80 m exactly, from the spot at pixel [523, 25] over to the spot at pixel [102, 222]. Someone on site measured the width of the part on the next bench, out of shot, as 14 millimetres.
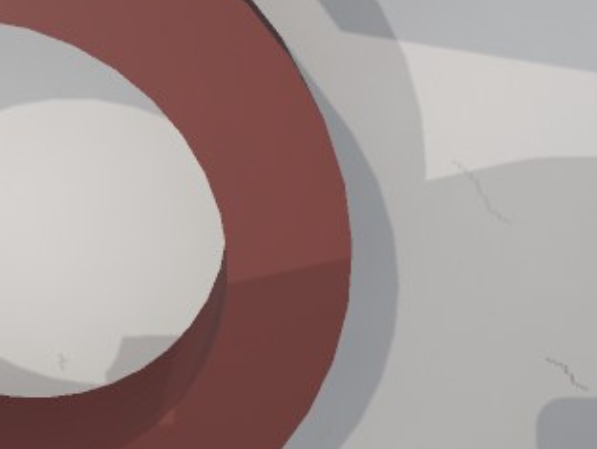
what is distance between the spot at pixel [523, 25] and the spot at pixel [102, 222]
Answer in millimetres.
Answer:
Roughly 80 millimetres. The 80 m figure must have the wrong number or unit.
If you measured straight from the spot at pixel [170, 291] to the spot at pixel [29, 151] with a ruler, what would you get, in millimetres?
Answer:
36 millimetres
